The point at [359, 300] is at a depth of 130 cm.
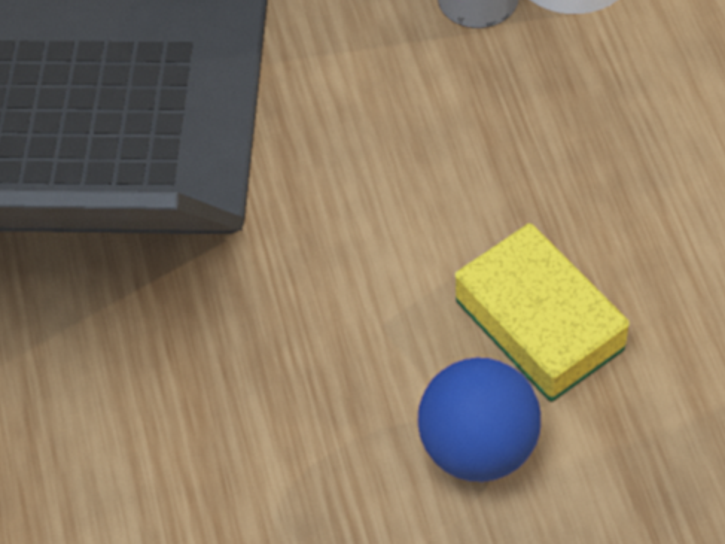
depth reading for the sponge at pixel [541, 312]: 124 cm
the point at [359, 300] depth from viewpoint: 130 cm
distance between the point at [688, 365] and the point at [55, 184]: 51 cm
